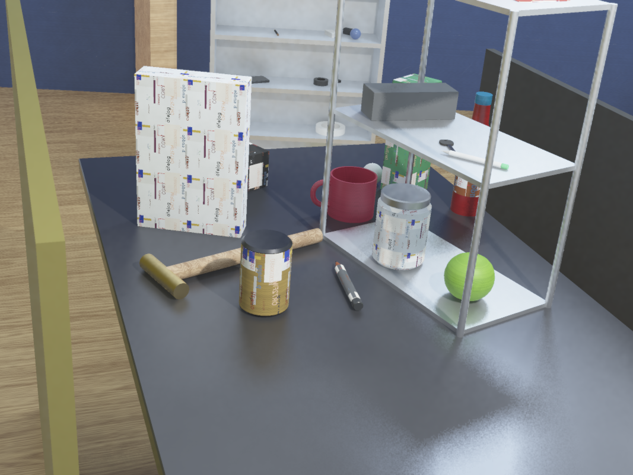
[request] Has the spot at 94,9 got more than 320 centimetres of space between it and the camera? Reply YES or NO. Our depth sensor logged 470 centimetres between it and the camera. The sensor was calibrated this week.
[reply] YES
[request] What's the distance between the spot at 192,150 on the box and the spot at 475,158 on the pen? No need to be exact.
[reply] 55 centimetres
